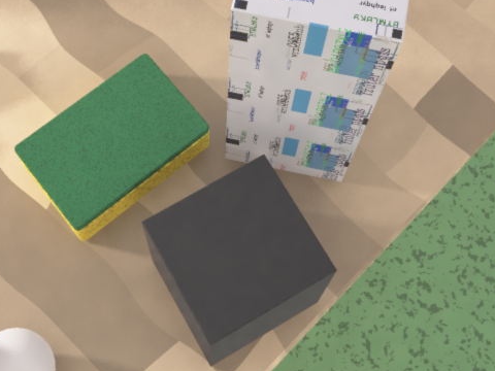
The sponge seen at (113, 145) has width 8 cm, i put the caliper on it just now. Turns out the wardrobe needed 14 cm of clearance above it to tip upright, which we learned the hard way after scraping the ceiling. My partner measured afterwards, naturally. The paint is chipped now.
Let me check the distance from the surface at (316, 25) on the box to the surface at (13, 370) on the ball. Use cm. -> 29 cm
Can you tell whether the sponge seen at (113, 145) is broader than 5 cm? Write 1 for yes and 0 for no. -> 1
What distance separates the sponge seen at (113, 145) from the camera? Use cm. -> 63 cm
